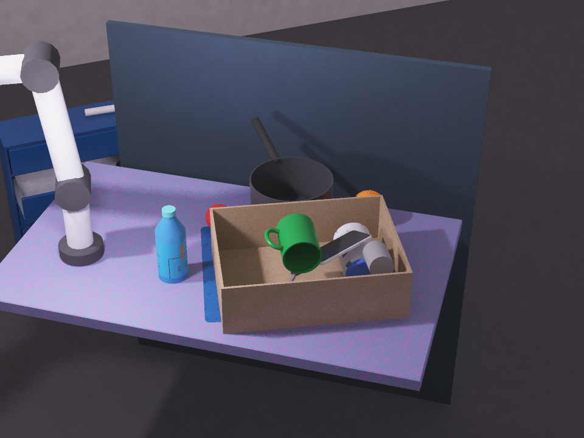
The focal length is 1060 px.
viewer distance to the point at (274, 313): 2.21 metres
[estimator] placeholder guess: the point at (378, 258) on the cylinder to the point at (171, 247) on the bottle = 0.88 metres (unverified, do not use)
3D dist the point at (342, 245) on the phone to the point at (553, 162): 2.32 metres
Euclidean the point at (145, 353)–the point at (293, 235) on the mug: 1.32 metres
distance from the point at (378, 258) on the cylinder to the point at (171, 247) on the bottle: 0.45 metres
